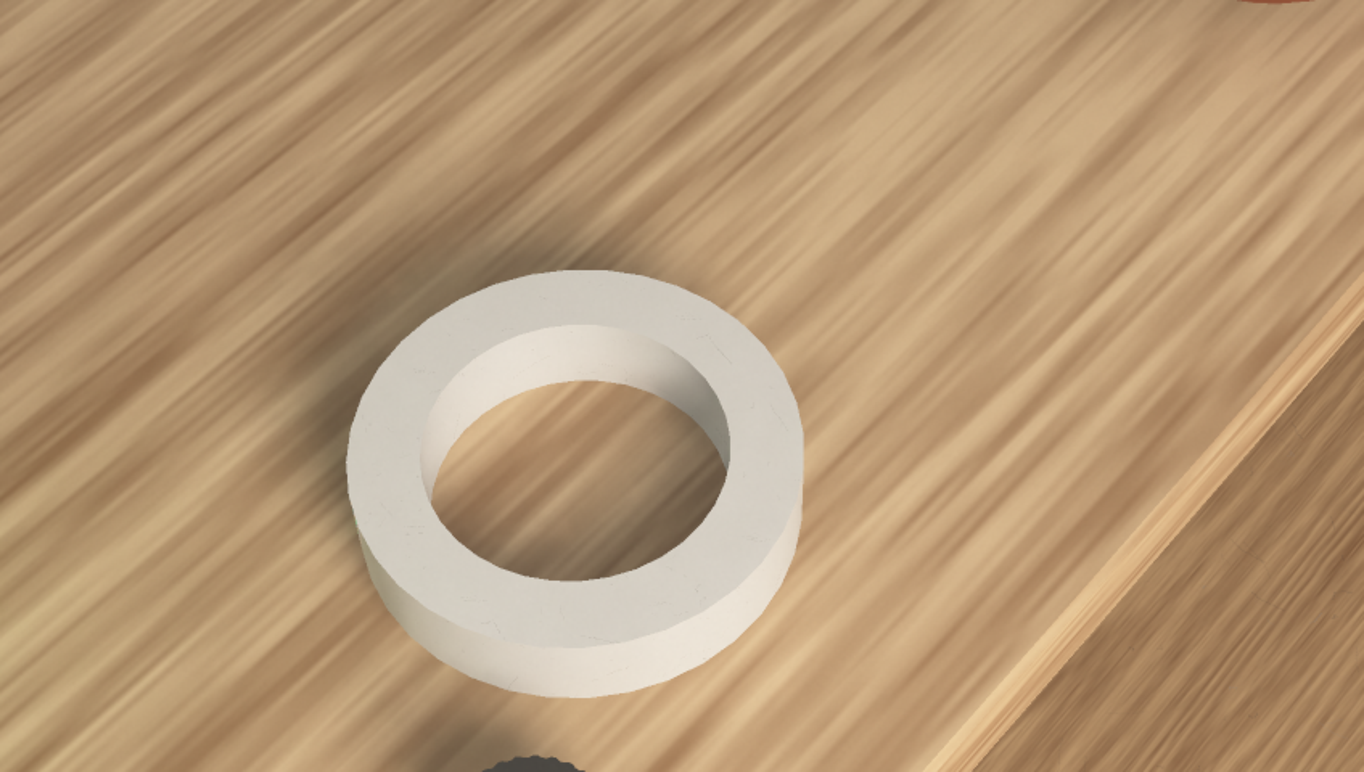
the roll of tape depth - 53.9 centimeters
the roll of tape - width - 11 centimeters
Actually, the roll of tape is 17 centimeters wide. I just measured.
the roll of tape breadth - 17 centimeters
